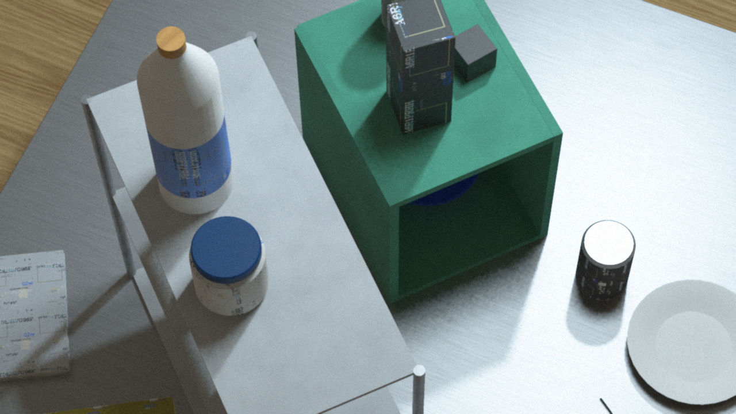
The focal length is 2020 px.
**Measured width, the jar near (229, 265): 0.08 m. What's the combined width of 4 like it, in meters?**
0.32

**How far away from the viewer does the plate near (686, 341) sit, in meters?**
2.67

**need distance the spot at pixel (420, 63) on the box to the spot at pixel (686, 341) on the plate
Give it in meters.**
0.59

